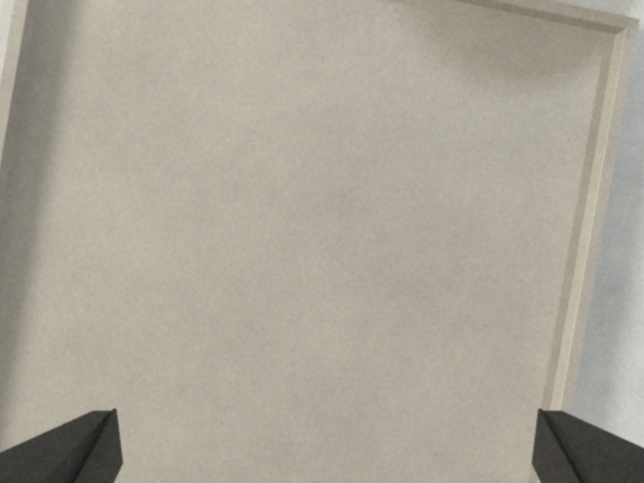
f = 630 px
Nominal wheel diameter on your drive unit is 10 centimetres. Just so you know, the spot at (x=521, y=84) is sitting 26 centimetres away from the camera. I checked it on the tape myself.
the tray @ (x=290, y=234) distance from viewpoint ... 25 centimetres
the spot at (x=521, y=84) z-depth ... 26 centimetres
